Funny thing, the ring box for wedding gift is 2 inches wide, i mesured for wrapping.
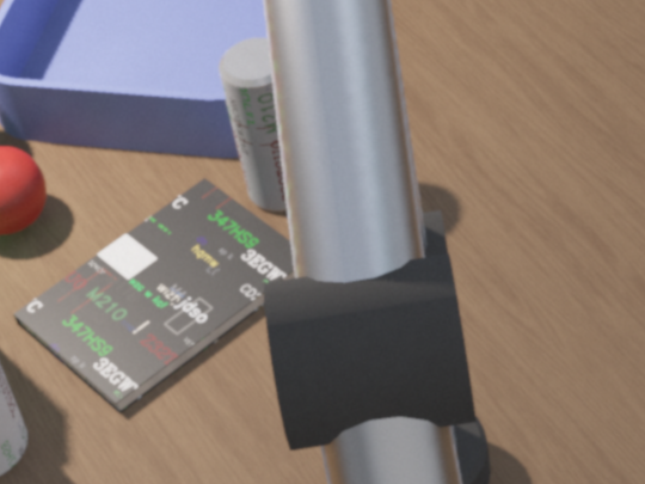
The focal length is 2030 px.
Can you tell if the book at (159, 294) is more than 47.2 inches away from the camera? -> Yes
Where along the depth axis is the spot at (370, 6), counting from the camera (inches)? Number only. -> 35.2
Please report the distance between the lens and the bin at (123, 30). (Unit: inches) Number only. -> 67.4
